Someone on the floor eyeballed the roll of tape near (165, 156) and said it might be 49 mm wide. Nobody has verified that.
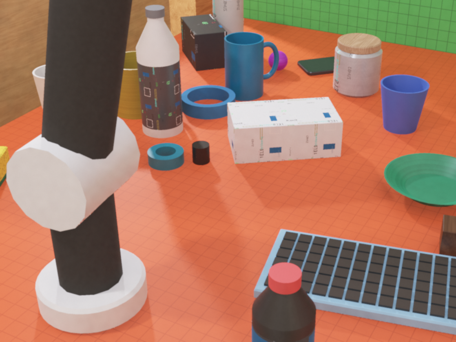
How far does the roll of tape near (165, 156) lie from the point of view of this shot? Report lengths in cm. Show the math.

Physical span ≈ 5.5 cm
Opposite edges: (147, 158), (183, 155)
Span in pixels = √((183 − 147)² + (158 − 155)²) = 36 px
Focal length ≈ 700 px
Depth = focal length × physical span / span in pixels = 700 × 5.5 / 36 = 106.9 cm
